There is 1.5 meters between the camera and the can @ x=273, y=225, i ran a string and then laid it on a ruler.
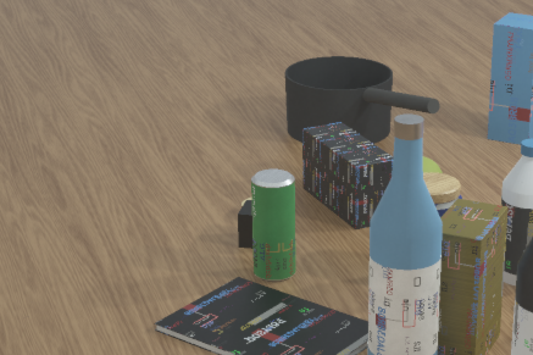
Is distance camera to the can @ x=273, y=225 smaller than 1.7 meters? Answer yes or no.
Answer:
Yes
